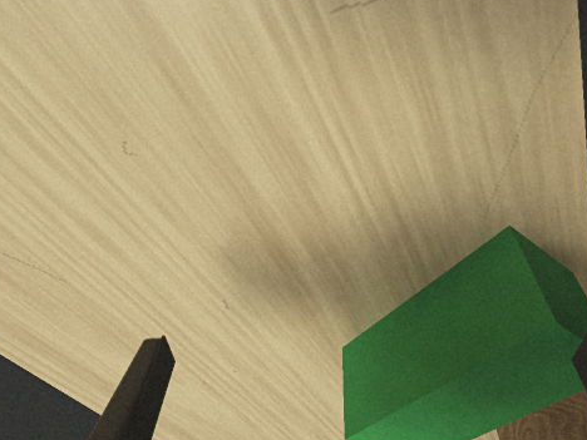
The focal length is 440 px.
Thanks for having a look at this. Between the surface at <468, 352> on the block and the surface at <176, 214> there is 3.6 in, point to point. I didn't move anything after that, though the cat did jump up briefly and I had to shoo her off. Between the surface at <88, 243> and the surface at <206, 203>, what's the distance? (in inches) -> 1.7
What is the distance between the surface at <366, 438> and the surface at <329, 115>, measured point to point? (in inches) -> 4.1
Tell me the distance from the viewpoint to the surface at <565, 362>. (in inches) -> 4.2
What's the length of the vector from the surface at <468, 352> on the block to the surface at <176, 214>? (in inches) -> 3.6
